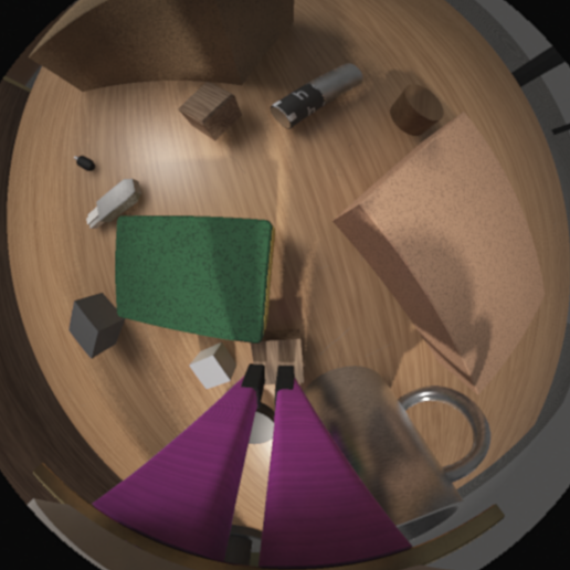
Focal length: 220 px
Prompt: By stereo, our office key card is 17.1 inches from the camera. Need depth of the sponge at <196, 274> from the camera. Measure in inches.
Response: approx. 3.7 inches

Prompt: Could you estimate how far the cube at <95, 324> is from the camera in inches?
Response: approx. 4 inches

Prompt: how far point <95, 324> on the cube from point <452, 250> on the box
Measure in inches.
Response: approx. 7.8 inches

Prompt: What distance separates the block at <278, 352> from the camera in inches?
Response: approx. 4.5 inches

